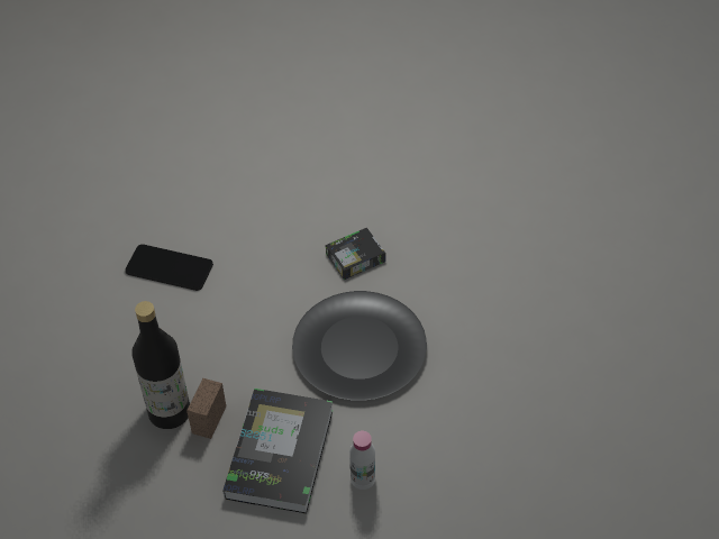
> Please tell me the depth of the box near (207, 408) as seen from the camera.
Roughly 210 cm.
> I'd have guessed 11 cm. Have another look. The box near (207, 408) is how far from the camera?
I'd estimate 210 cm.
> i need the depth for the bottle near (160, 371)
203 cm.
